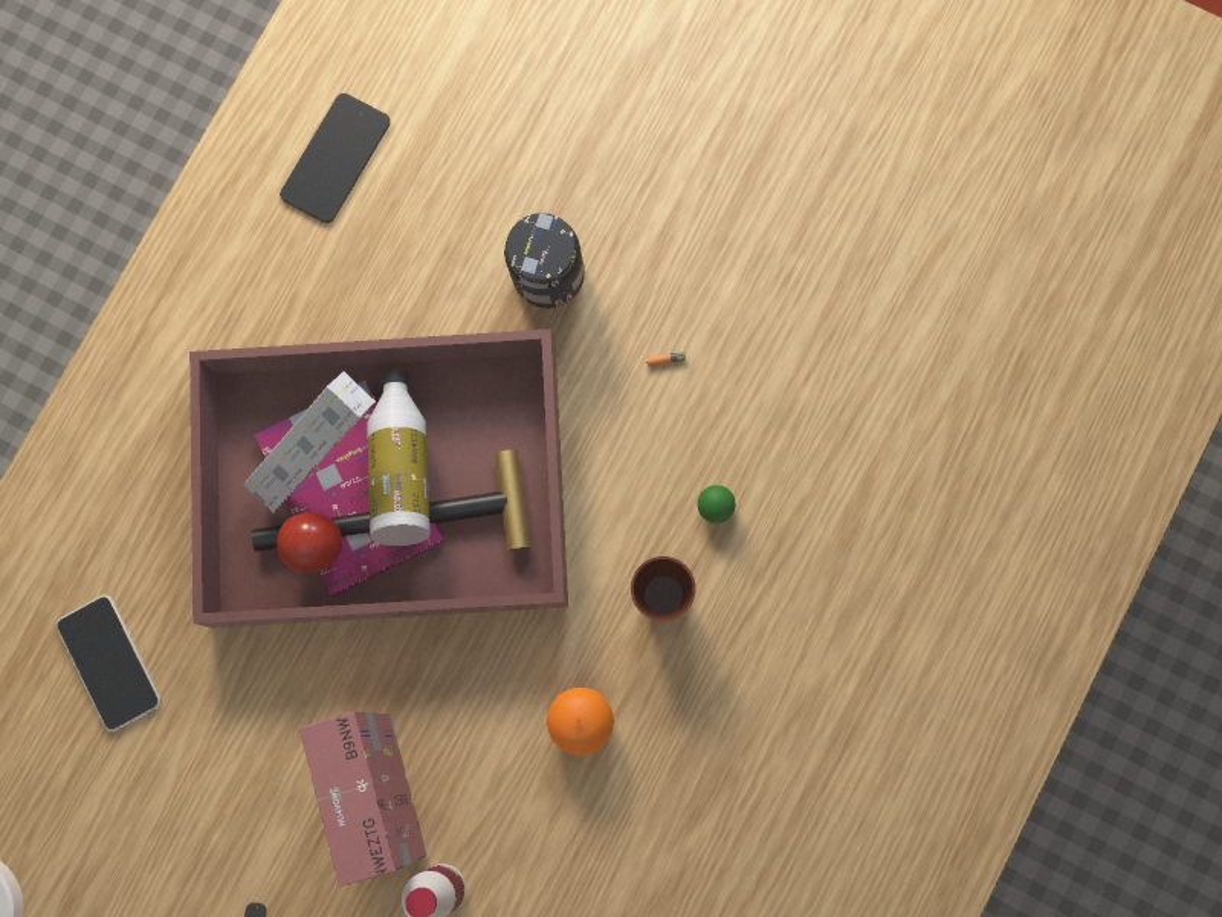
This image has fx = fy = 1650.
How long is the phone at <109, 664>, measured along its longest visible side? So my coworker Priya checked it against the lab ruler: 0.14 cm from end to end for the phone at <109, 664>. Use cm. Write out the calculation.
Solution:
0.14 cm can't be right, so I'll go by the picture.
Distance from the camera ≈ 183.2 cm
Endpoints: (80, 606), (136, 718)
Apparent size = √((136 - 80)² + (718 - 606)²) = 125 px
Actual size = distance from the camera × apparent size / focal length = 183.2 × 125 / 1650 = 13.9 cm
